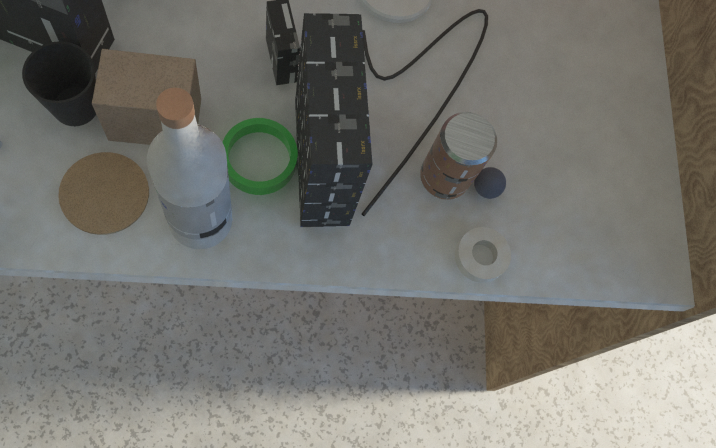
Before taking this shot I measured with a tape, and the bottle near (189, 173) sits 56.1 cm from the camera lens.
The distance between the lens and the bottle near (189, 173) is 56.1 cm.
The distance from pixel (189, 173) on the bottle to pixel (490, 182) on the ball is 31.3 cm.
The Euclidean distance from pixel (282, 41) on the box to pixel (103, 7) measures 17.2 cm.
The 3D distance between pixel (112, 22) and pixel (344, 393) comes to 85.7 cm.
